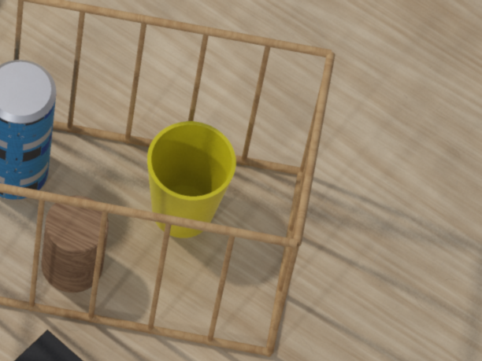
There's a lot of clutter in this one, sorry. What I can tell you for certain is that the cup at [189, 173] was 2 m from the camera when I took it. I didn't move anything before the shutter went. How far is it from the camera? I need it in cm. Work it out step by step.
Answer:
Distance from the camera ≈ 200.0 cm (as stated)
No estimate is needed, so the answer is 200.0 cm.
